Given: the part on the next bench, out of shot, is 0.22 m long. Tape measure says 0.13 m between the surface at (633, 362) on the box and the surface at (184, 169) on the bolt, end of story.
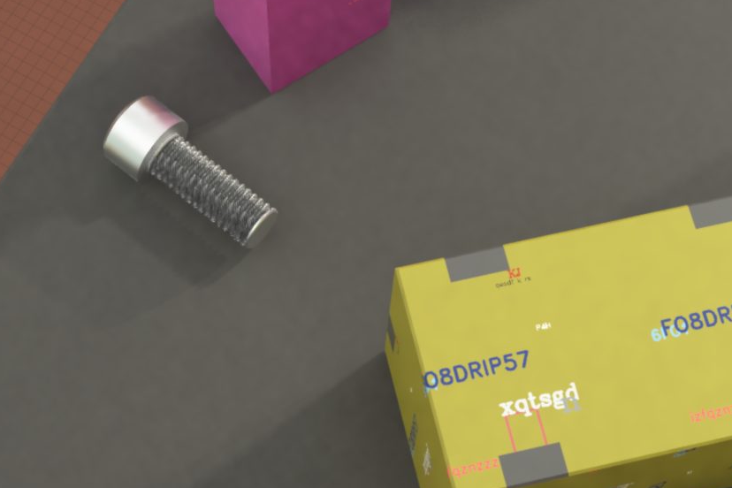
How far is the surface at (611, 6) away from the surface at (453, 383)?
0.149 m
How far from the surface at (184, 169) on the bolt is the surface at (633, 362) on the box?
I'll go with the given 0.13 m.
